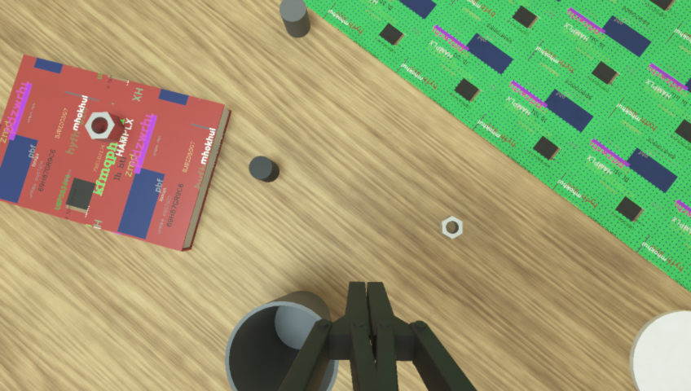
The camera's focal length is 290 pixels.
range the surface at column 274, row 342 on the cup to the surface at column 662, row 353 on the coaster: 36.5 centimeters
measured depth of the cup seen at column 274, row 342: 27.6 centimeters
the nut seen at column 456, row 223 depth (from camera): 28.5 centimeters
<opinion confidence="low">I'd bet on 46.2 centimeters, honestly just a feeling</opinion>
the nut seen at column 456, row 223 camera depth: 28.5 centimeters
